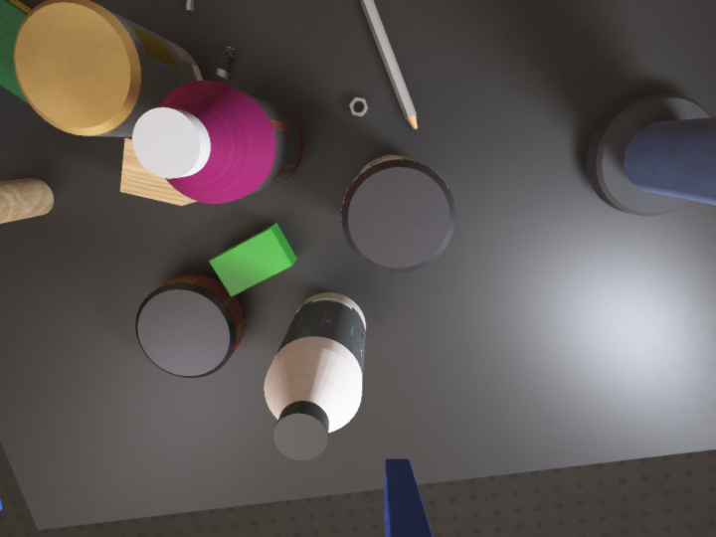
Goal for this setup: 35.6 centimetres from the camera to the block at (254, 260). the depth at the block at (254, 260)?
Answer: about 37.4 centimetres
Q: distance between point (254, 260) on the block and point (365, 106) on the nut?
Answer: about 14.9 centimetres
